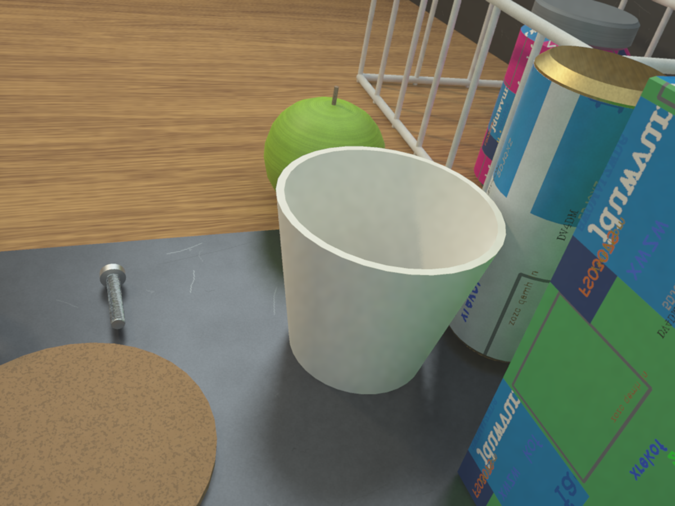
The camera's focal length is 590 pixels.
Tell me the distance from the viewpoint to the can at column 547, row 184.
220 millimeters
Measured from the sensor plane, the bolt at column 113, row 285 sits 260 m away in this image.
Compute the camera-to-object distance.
About 264 millimeters, going by the photo. Is 260 m a typo?
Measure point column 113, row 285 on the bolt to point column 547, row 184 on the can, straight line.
188 millimeters
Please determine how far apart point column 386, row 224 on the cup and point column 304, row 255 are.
78 millimeters
